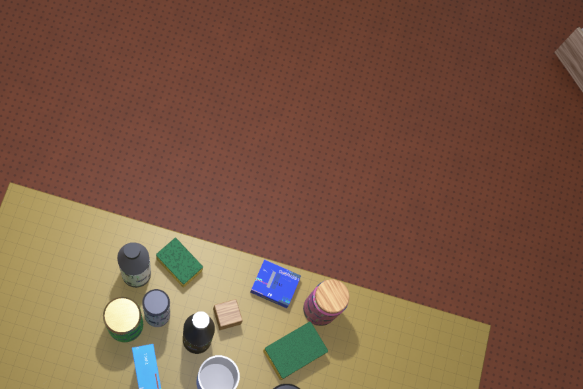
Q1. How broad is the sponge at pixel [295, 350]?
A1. Close to 7 cm.

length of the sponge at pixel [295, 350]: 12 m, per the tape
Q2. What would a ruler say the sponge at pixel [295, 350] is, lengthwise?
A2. 12 m can't be right. It looks like about 12 cm.

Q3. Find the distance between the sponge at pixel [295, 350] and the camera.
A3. 156 cm, roughly.

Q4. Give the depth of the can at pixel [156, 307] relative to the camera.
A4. Looks like 147 cm.

